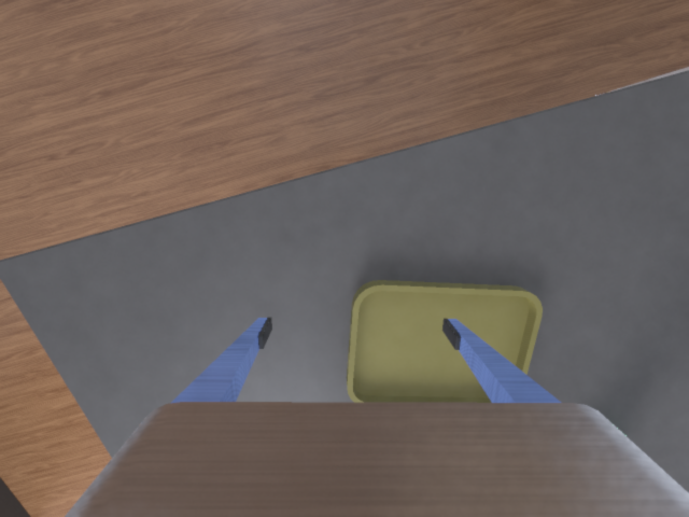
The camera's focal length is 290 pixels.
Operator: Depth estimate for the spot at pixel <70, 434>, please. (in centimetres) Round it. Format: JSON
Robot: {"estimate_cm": 112}
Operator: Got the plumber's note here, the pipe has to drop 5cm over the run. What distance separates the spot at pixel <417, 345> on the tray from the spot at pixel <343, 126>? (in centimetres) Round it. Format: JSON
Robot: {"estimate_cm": 74}
